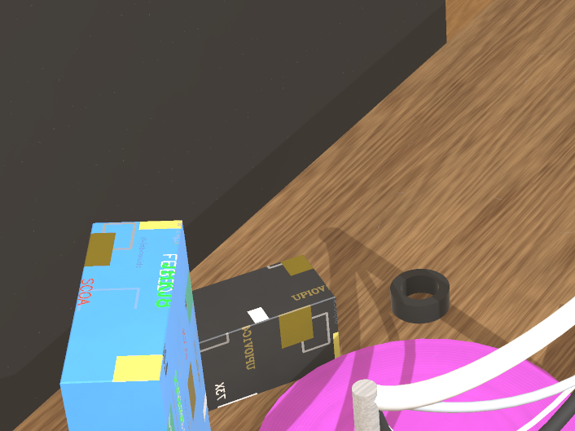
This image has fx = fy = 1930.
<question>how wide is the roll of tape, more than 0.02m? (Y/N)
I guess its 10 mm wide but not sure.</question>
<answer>Y</answer>
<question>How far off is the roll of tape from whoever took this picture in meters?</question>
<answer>1.61m</answer>
